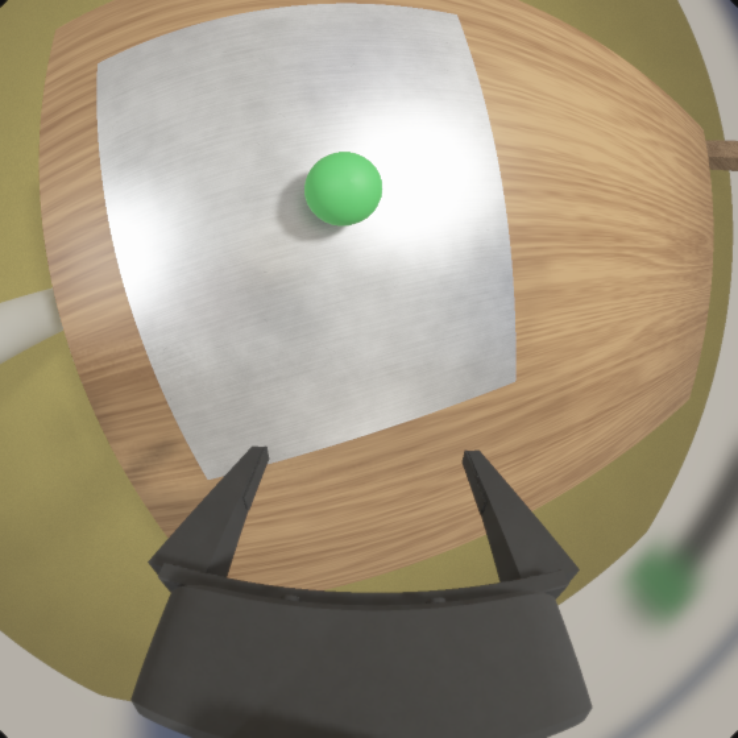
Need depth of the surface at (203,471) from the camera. The surface at (203,471) sits 28.2 cm from the camera.
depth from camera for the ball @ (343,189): In camera coordinates, the ball @ (343,189) has a depth of 18.3 cm.
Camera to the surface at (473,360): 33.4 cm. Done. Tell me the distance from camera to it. The surface at (473,360) sits 33.4 cm from the camera.
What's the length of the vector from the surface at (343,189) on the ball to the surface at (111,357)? Taking depth into account, the surface at (343,189) on the ball and the surface at (111,357) are 24.9 cm apart.
